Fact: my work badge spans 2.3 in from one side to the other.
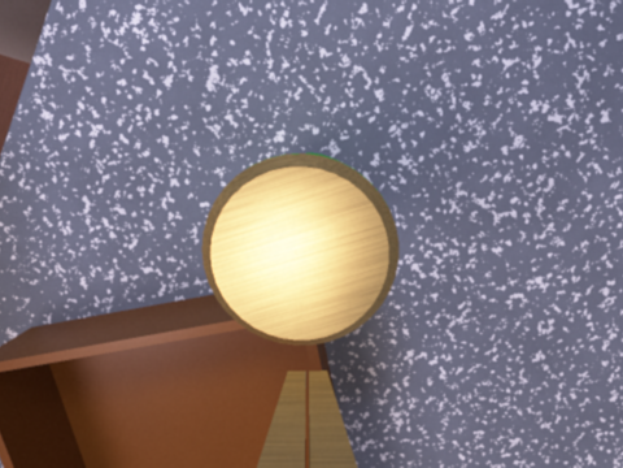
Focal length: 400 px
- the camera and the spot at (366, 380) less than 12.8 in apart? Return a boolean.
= True
